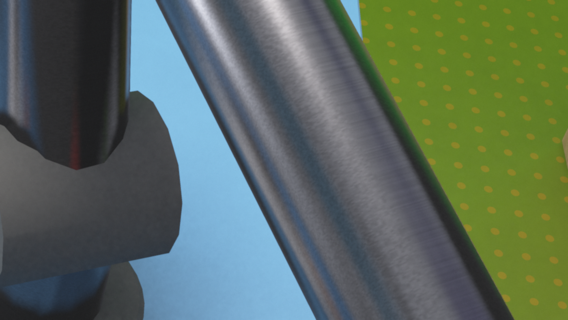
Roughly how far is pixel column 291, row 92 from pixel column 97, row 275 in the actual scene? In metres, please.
0.333 m
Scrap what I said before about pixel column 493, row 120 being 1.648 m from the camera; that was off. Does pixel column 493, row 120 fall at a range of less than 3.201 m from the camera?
yes
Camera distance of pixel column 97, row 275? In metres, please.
1.09 m
